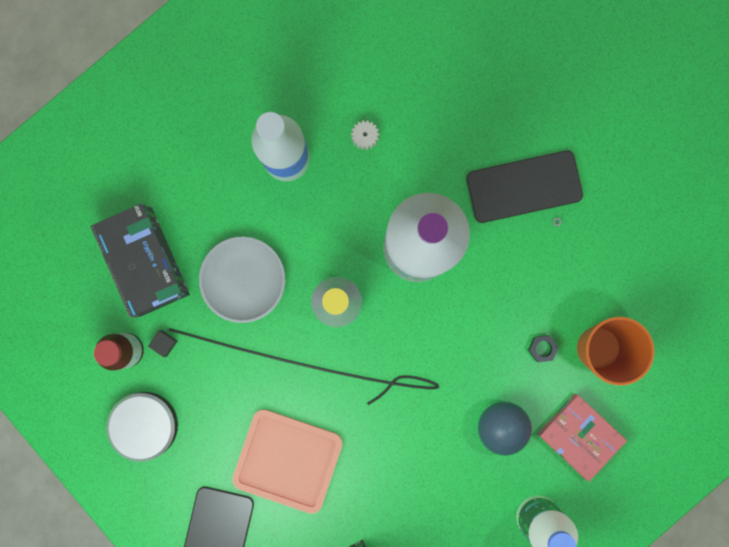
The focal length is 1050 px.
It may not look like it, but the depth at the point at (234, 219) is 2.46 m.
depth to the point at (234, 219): 2.46 m
